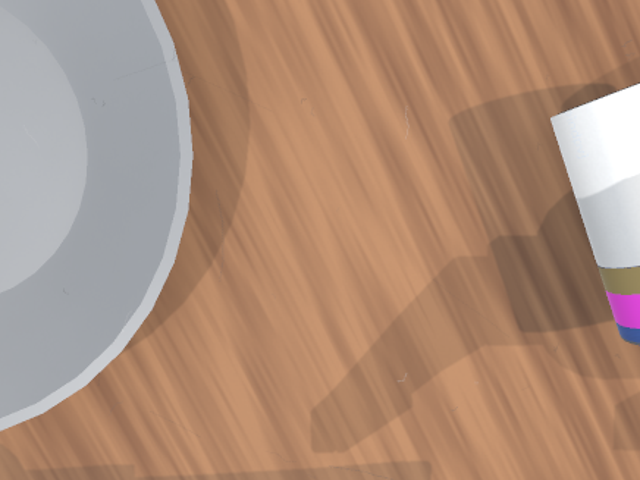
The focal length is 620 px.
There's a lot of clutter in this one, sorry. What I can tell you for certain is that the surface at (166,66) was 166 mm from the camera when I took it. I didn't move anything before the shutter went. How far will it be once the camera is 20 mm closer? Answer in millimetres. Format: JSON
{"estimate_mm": 146}
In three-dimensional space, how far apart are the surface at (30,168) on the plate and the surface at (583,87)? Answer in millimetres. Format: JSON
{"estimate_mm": 165}
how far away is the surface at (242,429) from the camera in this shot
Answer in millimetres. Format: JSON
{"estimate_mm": 197}
